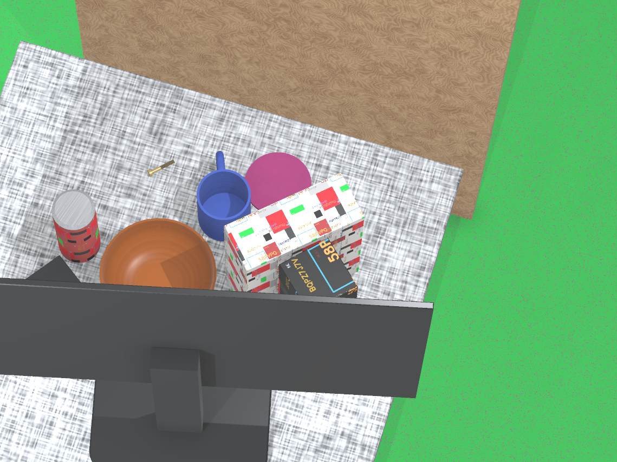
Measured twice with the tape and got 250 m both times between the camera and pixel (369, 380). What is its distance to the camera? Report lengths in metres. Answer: It looks closer to 3.21 m, so I'd double-check that 250 m.
